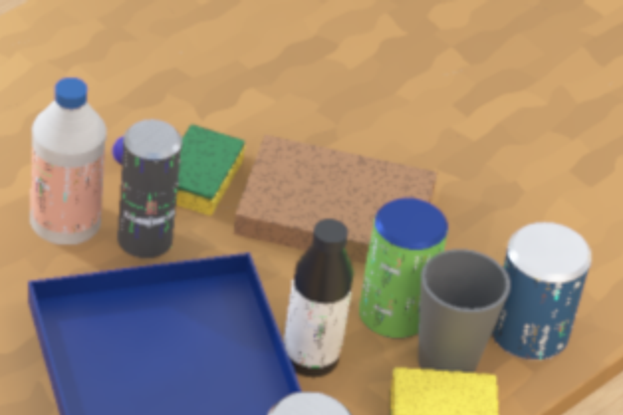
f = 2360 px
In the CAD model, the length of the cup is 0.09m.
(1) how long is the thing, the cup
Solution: The answer is 0.09m.
